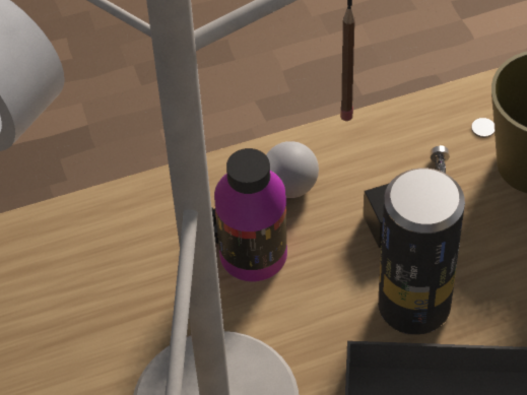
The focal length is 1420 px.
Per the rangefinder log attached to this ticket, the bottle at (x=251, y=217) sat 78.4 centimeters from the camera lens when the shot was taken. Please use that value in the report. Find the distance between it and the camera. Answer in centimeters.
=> 78.4 centimeters.
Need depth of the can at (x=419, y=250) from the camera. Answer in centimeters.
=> About 74.1 centimeters.
